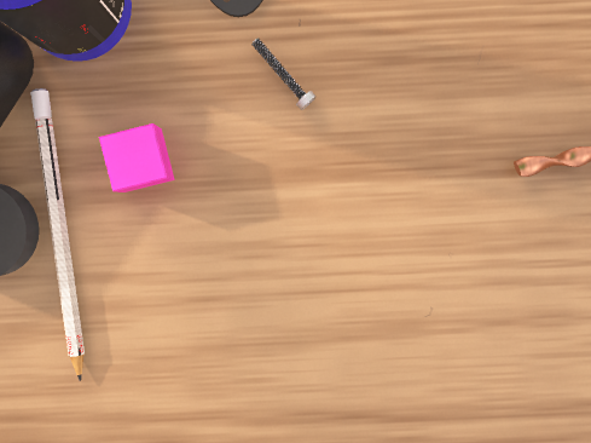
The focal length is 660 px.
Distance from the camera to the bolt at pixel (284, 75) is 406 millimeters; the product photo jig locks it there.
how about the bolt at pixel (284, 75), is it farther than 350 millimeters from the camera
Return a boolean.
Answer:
true
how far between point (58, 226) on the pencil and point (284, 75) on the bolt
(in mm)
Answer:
approx. 166 millimeters
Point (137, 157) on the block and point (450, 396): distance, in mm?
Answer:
approx. 245 millimeters
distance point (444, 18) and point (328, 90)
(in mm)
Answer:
approx. 83 millimeters
